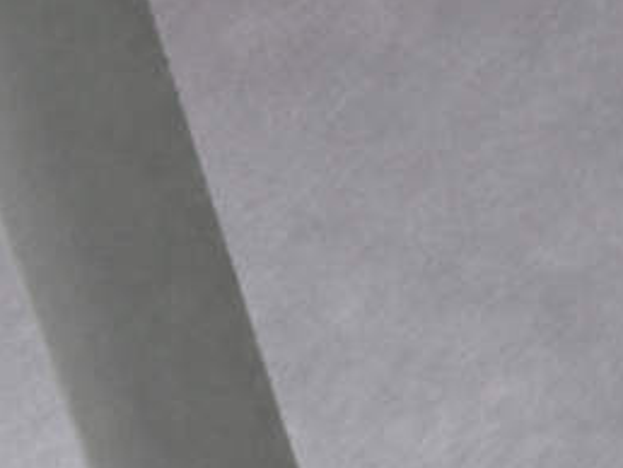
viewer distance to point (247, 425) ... 91 cm
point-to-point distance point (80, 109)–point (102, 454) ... 10 cm
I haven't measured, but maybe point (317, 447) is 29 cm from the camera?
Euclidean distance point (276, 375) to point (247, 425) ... 147 cm
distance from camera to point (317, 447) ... 233 cm
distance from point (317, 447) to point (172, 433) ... 143 cm
